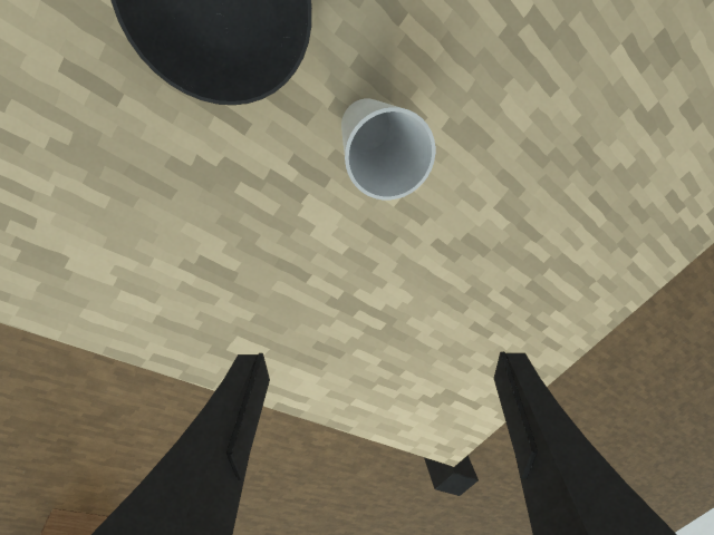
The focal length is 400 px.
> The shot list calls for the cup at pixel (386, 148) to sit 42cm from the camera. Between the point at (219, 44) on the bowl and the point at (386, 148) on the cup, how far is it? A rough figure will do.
Approximately 17cm.
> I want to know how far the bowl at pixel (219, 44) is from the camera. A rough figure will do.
Approximately 35cm.
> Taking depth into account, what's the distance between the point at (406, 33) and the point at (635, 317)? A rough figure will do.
Approximately 189cm.
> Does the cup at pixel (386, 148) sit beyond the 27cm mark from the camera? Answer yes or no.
Yes.
